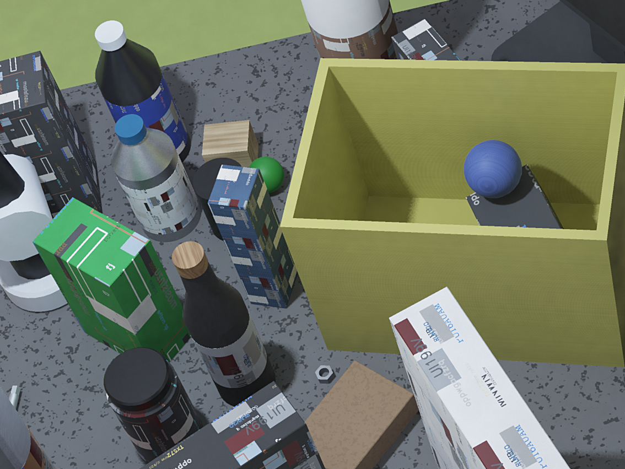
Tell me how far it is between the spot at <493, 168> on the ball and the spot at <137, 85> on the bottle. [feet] 1.3
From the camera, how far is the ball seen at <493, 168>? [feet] 6
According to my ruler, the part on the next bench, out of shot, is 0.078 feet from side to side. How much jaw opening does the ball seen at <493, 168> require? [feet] 0.2
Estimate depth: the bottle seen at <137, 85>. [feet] 6.5
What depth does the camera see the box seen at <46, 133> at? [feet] 6.4
